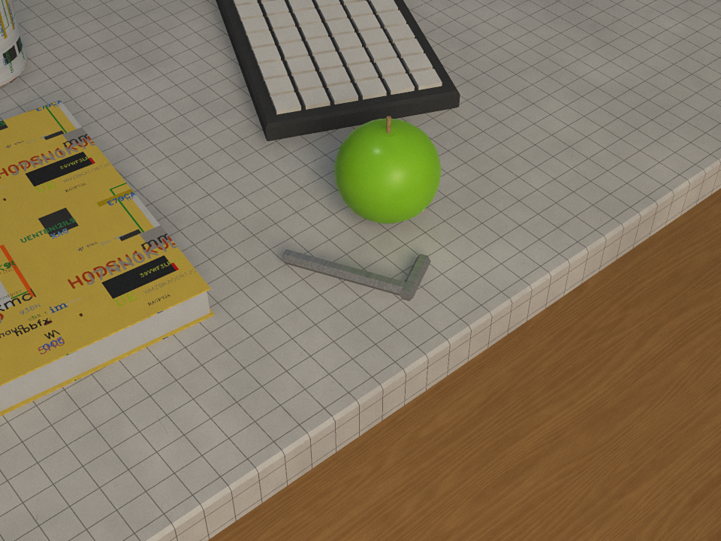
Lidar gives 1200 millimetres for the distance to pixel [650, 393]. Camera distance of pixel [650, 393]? 1200 millimetres.
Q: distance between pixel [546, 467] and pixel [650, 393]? Around 167 millimetres.
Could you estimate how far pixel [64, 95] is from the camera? Around 545 millimetres.
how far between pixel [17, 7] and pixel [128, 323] Around 284 millimetres.
